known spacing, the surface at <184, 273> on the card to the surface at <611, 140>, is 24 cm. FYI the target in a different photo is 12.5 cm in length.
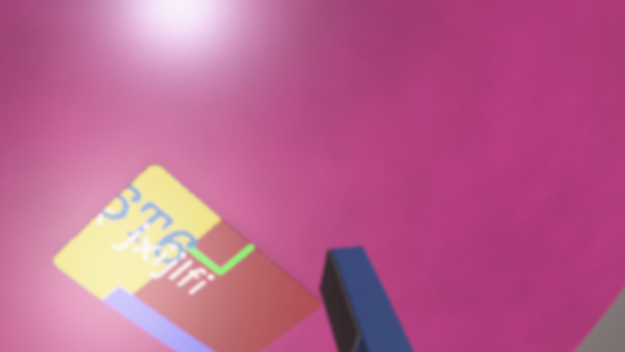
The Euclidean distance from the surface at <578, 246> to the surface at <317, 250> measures 17 cm.
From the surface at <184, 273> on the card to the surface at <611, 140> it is 24 cm.
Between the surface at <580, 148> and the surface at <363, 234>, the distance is 13 cm.
